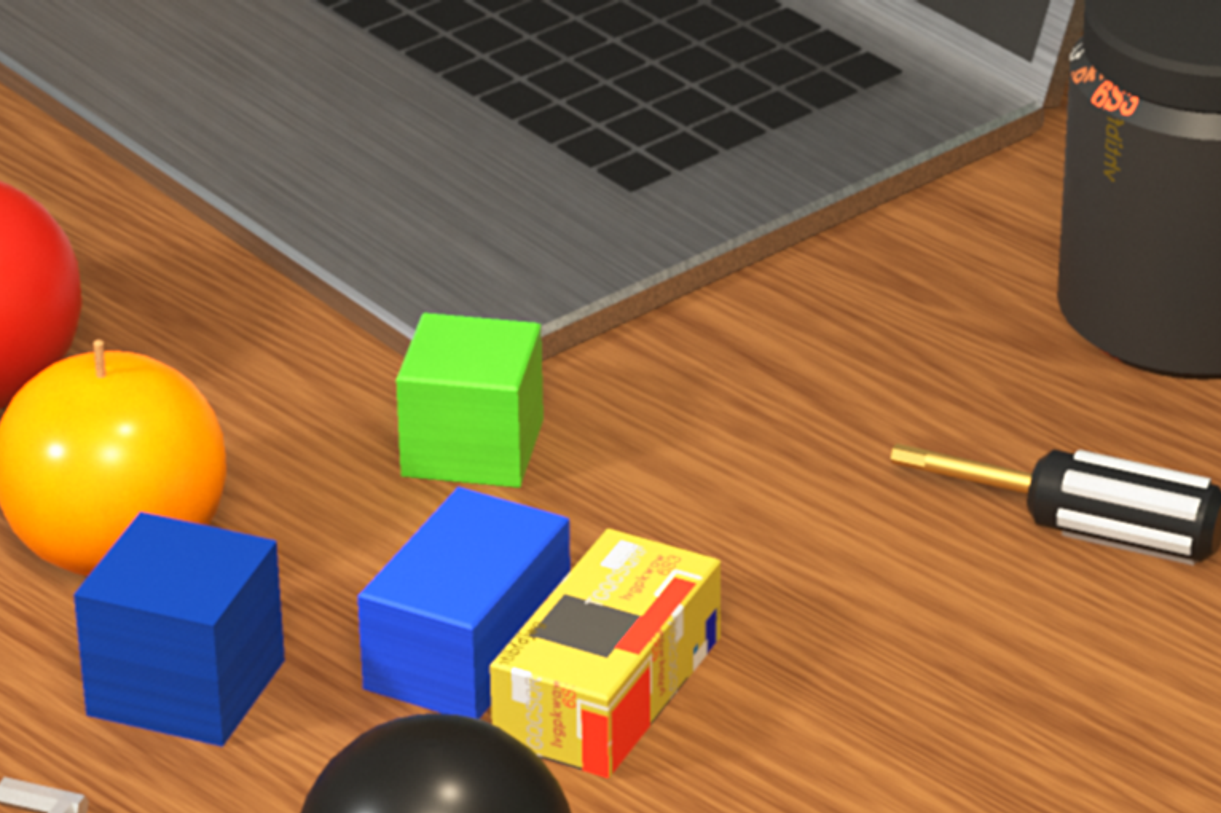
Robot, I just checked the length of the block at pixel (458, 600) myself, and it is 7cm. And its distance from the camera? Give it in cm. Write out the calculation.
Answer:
Real size ≈ 7.0 cm (given)
Edges: (395, 698), (512, 502)
Size in pixels = √((512 - 395)² + (698 - 502)²) = 228 px
Focal length ≈ 4360 px
Depth = focal length · real size / size in pixels = 4360 · 7.0 / 228 = 133.9 cm
